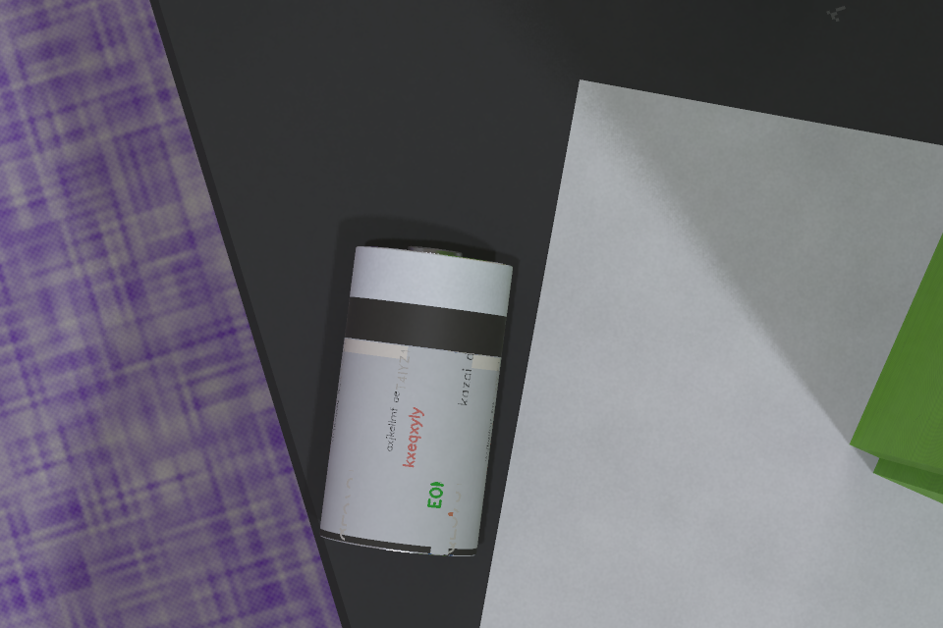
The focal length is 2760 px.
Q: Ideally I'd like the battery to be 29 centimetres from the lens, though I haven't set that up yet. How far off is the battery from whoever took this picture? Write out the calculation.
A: Real size ~ 3.2 cm
Endpoints: (338, 389), (494, 409)
Apparent size = sqrt((494 - 338)**2 + (409 - 389)**2) = 157 px
Distance from the camera = focal length * real size / apparent size = 2760 * 3.2 / 157 = 56.3 cm
